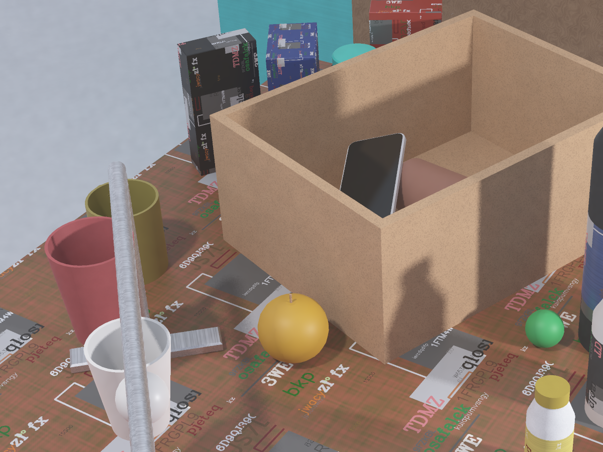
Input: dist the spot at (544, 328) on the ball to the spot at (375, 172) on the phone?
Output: 29.8 centimetres
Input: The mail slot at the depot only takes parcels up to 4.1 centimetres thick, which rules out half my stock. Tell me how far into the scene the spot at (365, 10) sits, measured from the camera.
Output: 201.4 centimetres
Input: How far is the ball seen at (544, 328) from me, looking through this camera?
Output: 130.3 centimetres
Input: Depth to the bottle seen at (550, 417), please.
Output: 111.5 centimetres
